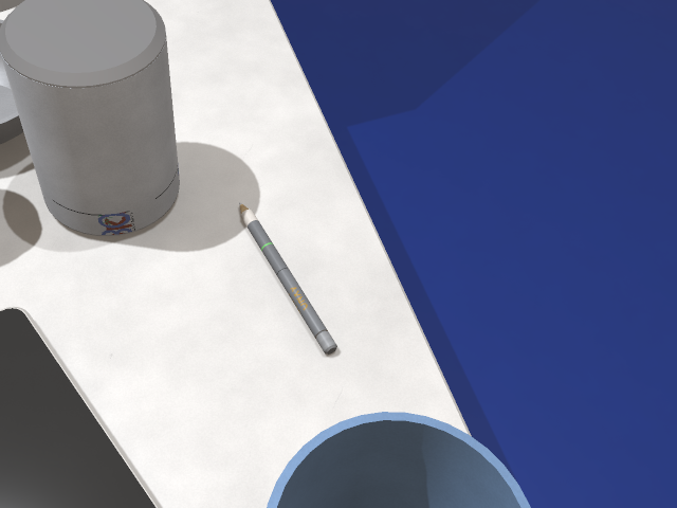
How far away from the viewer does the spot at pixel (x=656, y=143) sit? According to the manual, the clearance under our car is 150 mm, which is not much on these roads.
1477 mm.
